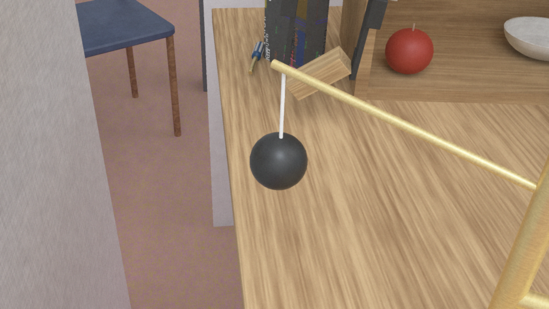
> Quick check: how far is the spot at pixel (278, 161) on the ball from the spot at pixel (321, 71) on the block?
Roughly 279mm
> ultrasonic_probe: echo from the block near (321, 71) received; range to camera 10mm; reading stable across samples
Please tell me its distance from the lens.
That 10mm doesn't fit this picture. I'd estimate 611mm.
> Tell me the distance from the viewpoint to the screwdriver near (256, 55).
Roughly 824mm
